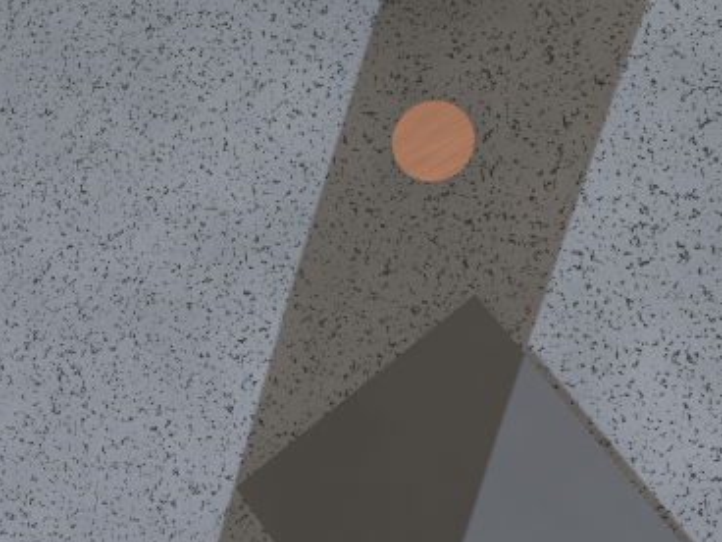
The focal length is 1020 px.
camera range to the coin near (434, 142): 32.2 cm.
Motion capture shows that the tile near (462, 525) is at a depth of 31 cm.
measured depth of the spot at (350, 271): 32.7 cm.
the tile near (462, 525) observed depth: 31 cm.
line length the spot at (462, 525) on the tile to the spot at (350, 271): 8.4 cm.
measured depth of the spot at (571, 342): 31.1 cm.
